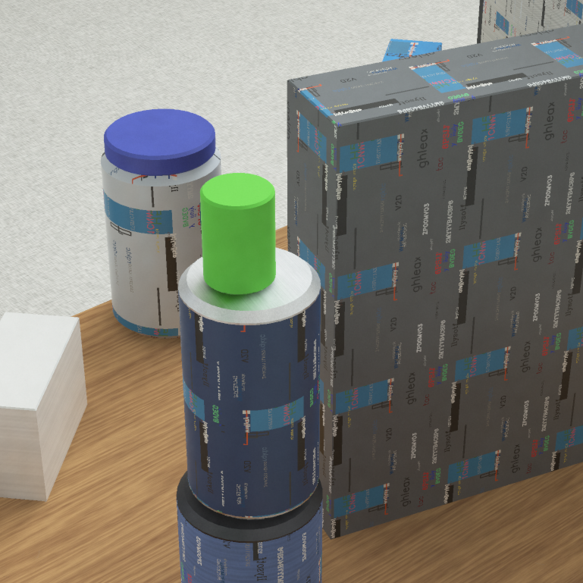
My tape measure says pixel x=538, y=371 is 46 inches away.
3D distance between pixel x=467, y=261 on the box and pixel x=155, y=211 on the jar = 13.8 inches
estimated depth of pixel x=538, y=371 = 46 inches
